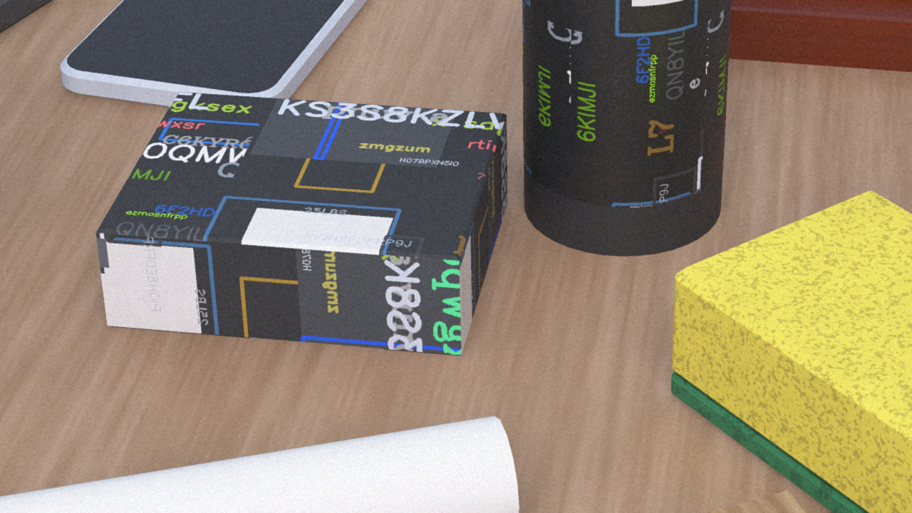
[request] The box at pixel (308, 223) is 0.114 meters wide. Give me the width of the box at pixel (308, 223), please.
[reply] I'll go with the given 0.114 meters.
